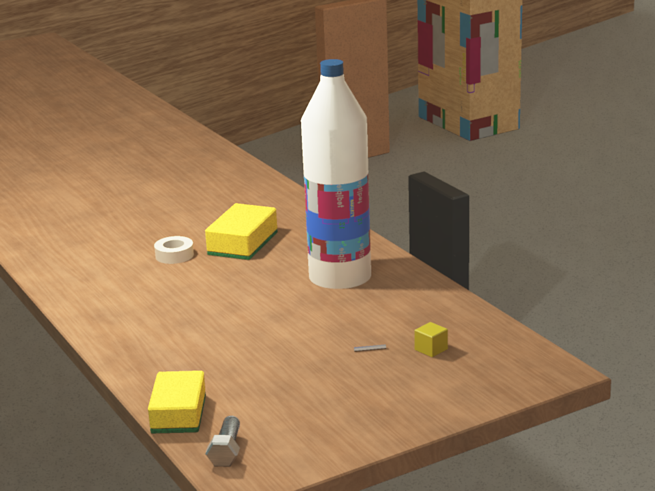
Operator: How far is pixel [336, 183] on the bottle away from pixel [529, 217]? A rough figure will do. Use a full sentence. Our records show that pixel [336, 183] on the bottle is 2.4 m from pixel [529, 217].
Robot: Measured point to point, pixel [336, 183] on the bottle and pixel [529, 217] are 2.4 m apart.
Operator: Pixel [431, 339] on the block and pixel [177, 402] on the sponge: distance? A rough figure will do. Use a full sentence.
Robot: A straight line from pixel [431, 339] on the block to pixel [177, 402] on the sponge would be 0.3 m long.
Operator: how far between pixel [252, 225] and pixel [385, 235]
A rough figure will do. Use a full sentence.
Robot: The direct distance between pixel [252, 225] and pixel [385, 235] works out to 2.1 m.
